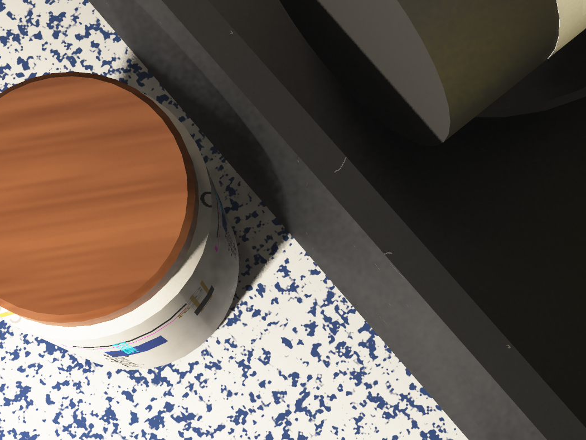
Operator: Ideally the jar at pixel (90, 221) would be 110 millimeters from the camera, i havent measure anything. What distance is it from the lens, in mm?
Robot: 384 millimeters from the camera.
